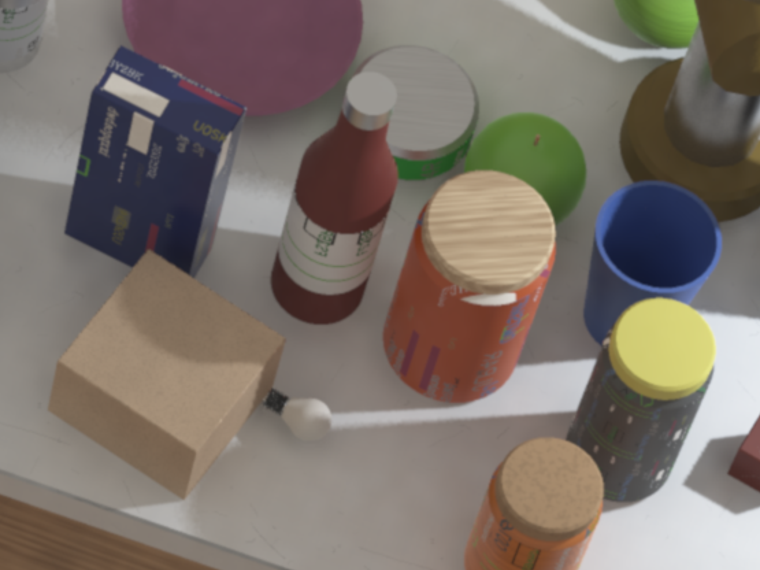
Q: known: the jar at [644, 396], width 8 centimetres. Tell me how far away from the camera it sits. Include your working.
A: Physical span = 8.0 cm (as stated)
Edges: (589, 377), (692, 422)
Span in pixels = sqrt((692 - 589)^2 + (422 - 377)^2) = 112 px
Focal length ≈ 5120 px
Depth = focal length * physical span / span in pixels = 5120 * 8.0 / 112 = 365.7 cm
